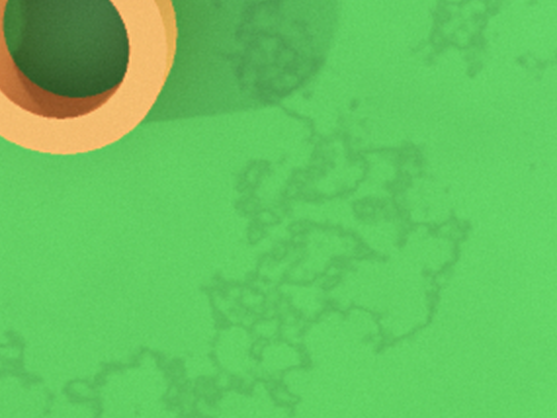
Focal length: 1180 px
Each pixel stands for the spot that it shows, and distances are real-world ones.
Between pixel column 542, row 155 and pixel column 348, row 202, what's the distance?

5 cm

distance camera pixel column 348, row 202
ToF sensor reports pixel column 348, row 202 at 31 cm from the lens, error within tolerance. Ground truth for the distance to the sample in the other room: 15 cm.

31 cm

